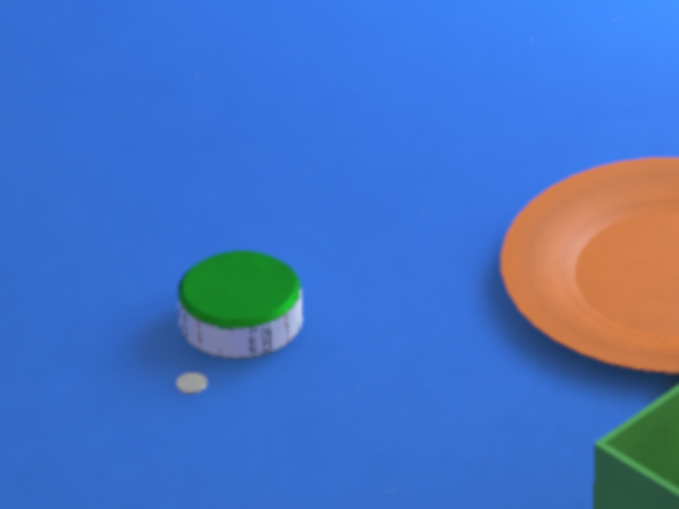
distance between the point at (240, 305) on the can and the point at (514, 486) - 0.24 metres
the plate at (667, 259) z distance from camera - 2.65 metres
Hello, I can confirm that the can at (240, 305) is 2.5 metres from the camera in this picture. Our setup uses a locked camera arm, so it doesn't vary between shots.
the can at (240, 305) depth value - 2.5 metres
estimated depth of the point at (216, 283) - 2.52 metres
